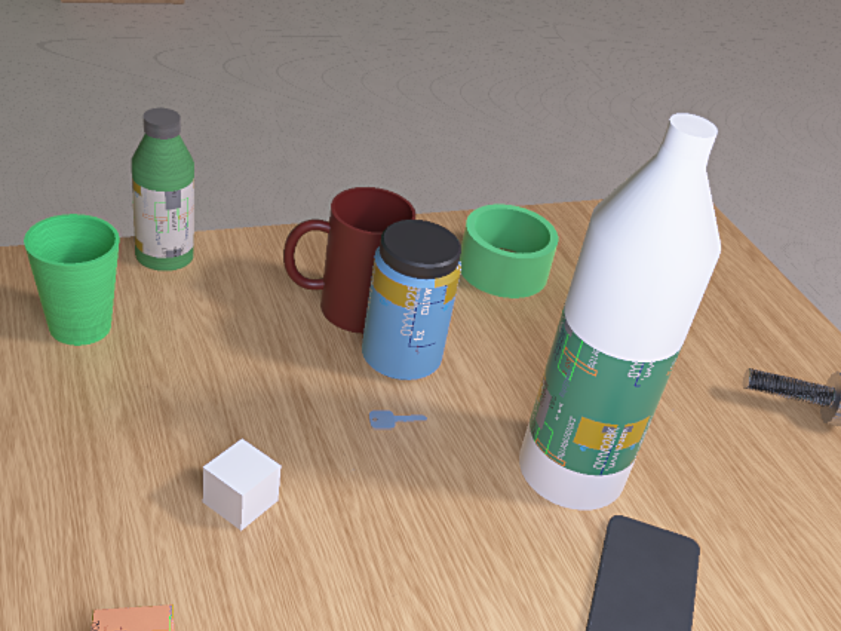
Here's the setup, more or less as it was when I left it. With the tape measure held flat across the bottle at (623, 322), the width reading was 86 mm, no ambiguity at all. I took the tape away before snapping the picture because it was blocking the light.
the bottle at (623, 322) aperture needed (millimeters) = 86
